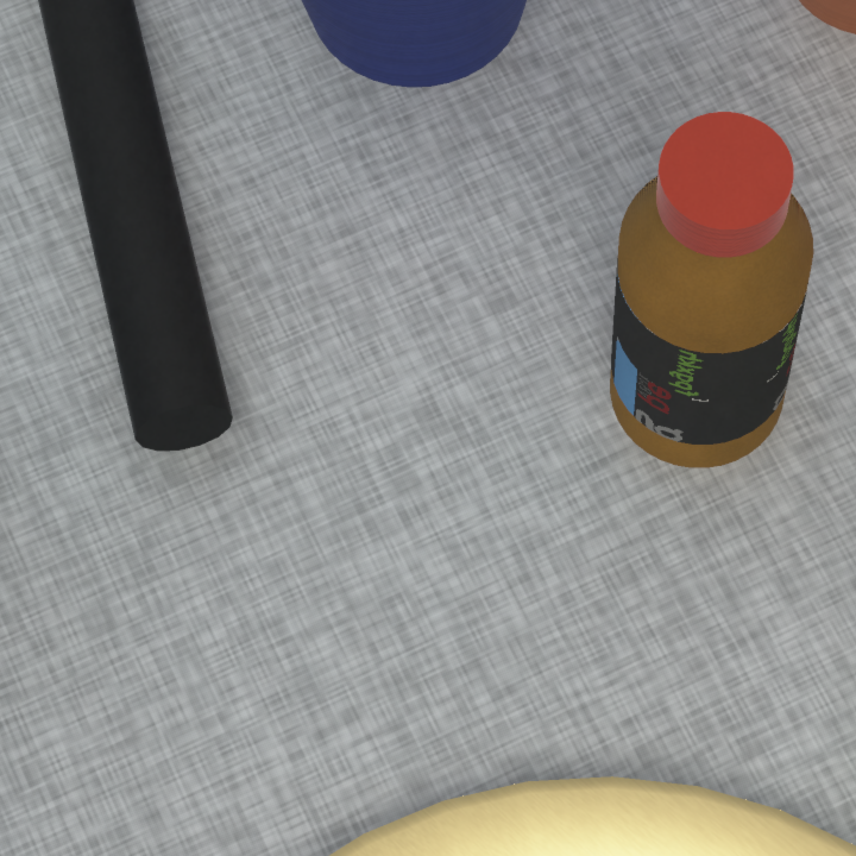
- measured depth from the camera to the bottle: 601 mm
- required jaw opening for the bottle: 44 mm
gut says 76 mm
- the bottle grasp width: 44 mm
